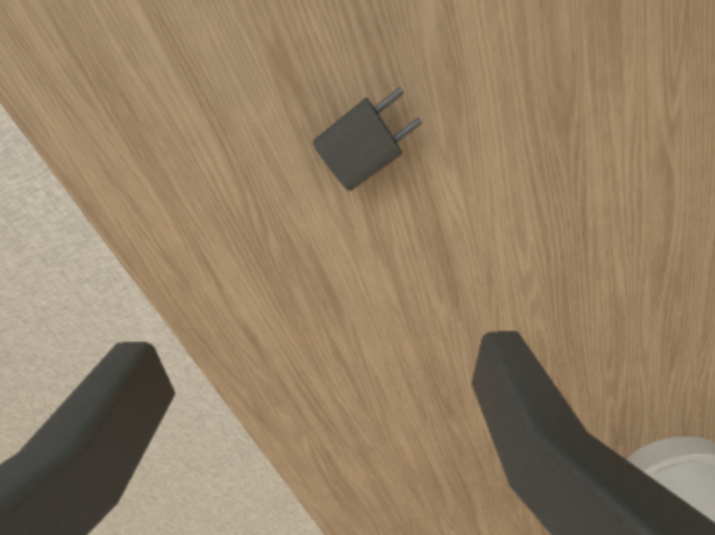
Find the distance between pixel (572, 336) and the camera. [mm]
Approx. 269 mm.

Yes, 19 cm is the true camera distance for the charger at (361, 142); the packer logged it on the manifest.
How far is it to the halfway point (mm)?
95 mm.

